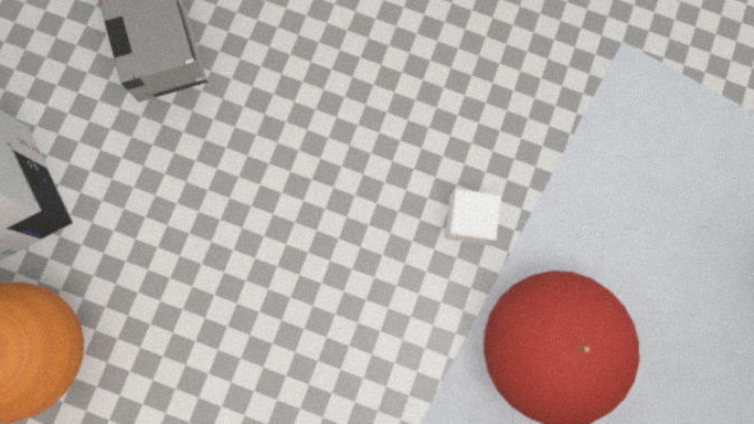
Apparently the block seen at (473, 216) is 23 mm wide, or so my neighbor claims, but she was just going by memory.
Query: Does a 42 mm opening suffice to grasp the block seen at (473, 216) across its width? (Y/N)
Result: Y
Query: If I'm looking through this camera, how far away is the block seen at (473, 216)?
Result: I'd estimate 410 mm.
